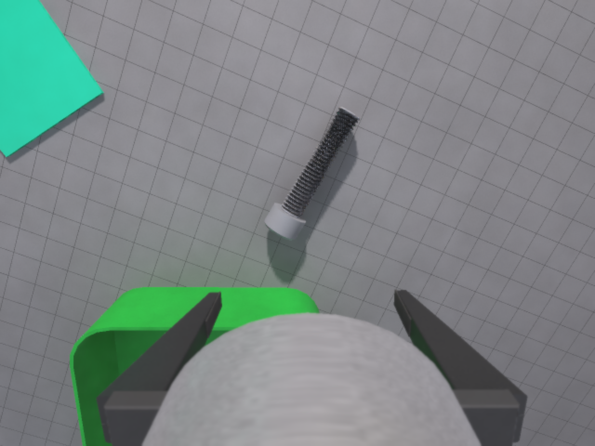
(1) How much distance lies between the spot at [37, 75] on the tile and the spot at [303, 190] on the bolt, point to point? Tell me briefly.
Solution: Just about 181mm.
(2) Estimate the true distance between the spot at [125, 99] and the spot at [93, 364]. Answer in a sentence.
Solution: It's about 177mm.
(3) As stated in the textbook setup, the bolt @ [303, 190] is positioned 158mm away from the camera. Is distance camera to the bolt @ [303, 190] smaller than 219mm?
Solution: Yes.
